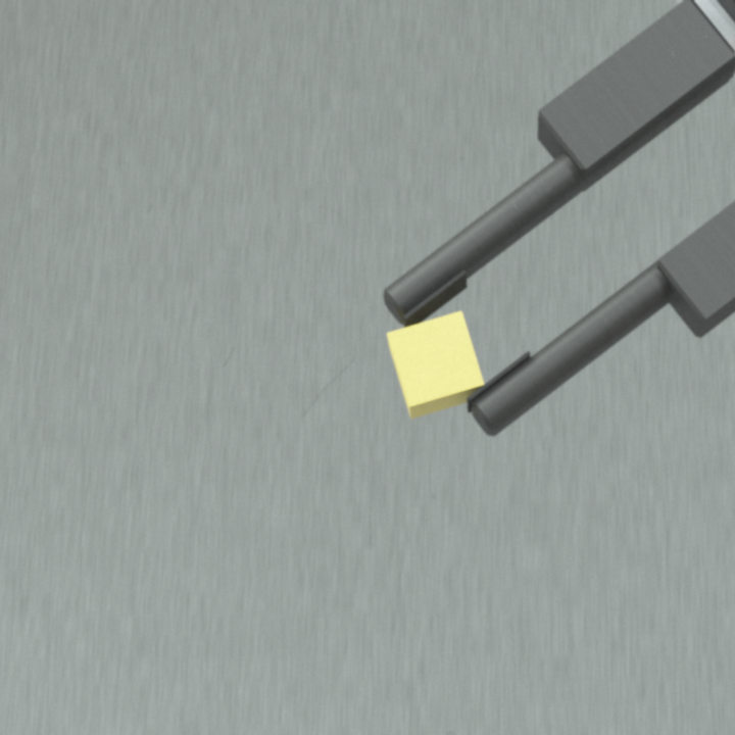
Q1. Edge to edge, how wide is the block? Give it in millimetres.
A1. 20 mm

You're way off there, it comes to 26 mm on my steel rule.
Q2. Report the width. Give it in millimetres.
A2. 26 mm

